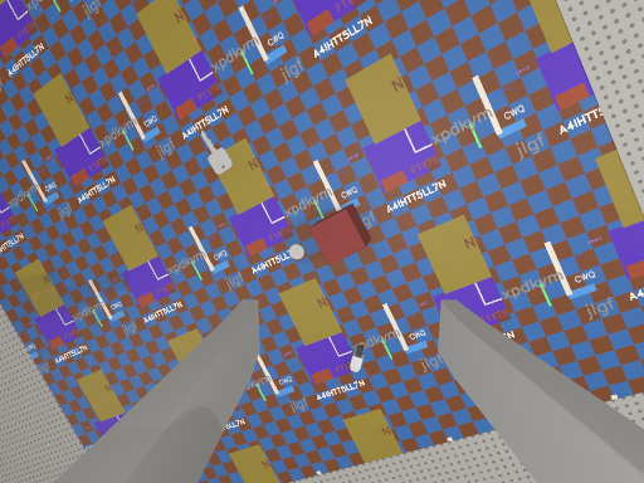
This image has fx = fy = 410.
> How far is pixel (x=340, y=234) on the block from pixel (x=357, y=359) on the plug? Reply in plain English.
A straight line from pixel (x=340, y=234) on the block to pixel (x=357, y=359) on the plug would be 16.6 centimeters long.
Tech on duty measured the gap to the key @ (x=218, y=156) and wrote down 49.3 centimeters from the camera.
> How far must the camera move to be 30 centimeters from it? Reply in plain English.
That comes to 19.3 centimeters.
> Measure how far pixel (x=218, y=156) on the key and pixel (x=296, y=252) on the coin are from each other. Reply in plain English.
Straight-line distance, pixel (x=218, y=156) on the key to pixel (x=296, y=252) on the coin: 14.9 centimeters.
